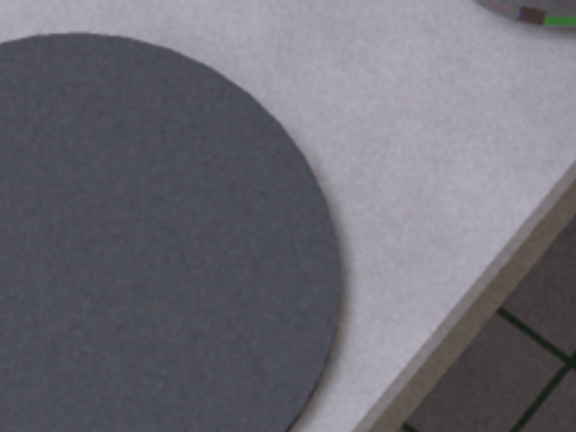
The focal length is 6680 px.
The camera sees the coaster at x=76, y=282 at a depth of 1.26 m.
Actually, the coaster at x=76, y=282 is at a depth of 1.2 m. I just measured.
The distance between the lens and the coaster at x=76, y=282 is 1.2 m.
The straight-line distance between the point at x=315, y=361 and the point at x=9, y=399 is 0.06 m.
